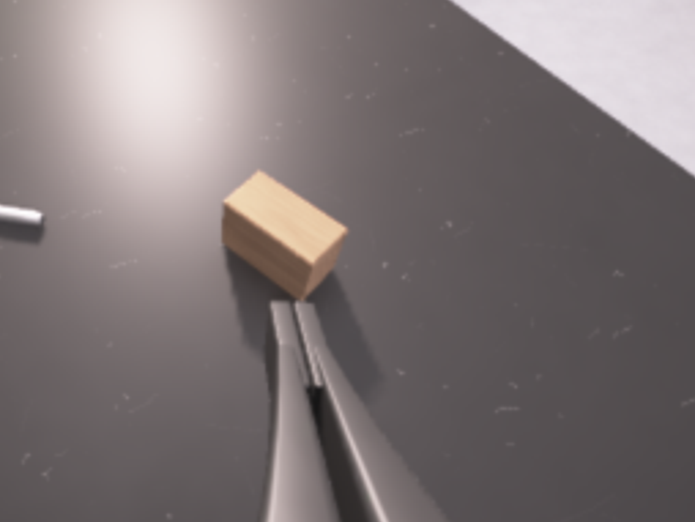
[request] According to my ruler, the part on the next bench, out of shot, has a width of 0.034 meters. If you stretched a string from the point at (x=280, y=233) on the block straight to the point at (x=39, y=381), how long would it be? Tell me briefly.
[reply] 0.141 meters
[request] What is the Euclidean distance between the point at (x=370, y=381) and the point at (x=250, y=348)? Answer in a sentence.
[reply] The distance is about 0.062 meters.
